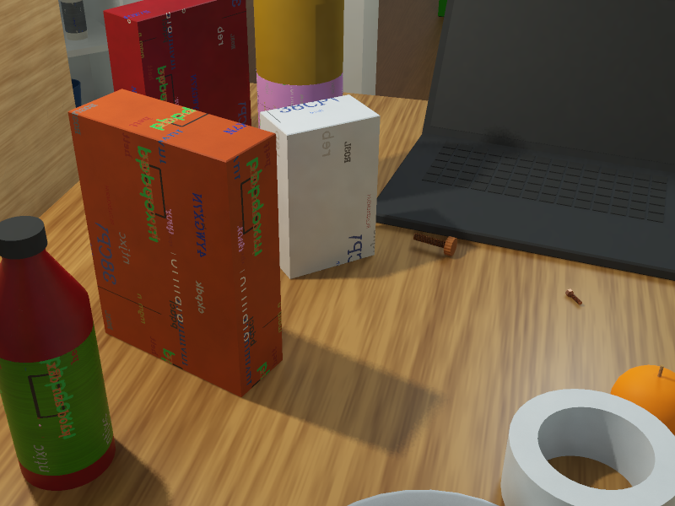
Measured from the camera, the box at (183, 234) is 61.5 centimeters away.
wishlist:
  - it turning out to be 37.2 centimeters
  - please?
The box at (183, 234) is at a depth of 61.5 centimeters.
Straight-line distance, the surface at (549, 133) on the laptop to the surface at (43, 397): 70.4 centimeters.
